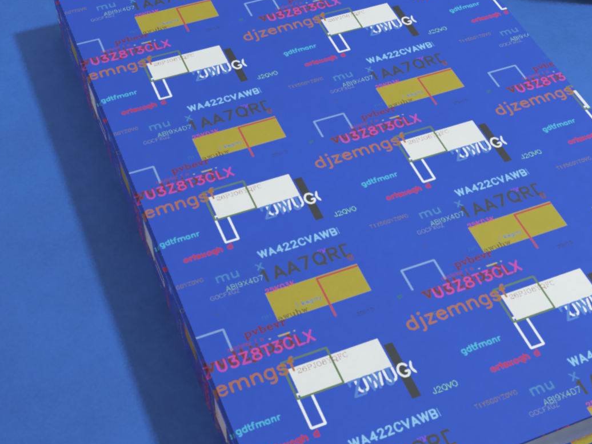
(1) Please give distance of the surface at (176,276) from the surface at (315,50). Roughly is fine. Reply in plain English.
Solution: A string stretched from the surface at (176,276) to the surface at (315,50) would measure 9cm.
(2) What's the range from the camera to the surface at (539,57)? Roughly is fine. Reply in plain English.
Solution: In camera coordinates, the surface at (539,57) has a depth of 30cm.
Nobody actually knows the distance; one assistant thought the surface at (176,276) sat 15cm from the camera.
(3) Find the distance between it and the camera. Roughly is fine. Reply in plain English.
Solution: The scene depth at the surface at (176,276) is 25cm.
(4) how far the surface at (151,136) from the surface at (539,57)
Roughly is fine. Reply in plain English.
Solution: A straight line from the surface at (151,136) to the surface at (539,57) would be 12cm long.
